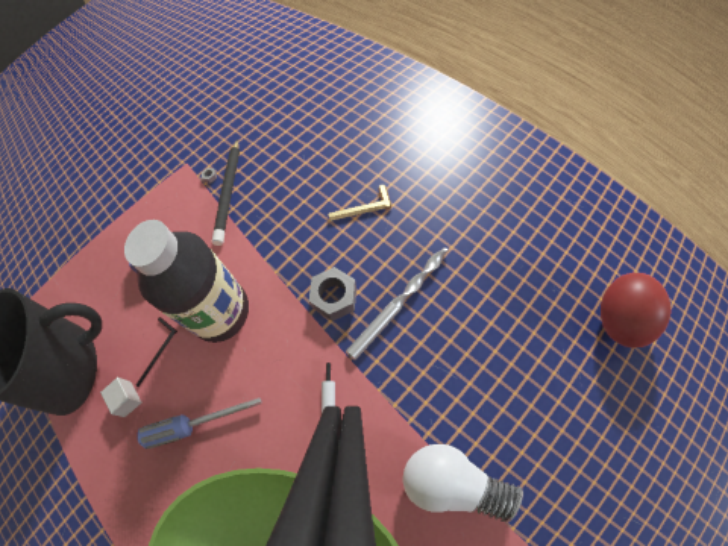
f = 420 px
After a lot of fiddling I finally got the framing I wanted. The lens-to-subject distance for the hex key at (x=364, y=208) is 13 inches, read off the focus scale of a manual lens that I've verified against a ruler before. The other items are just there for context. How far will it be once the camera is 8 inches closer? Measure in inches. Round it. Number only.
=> 5
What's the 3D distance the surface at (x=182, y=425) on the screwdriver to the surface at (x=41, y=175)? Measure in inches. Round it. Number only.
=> 15
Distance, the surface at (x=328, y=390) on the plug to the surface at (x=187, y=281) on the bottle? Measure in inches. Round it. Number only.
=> 5
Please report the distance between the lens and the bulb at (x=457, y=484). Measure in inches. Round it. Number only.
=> 8
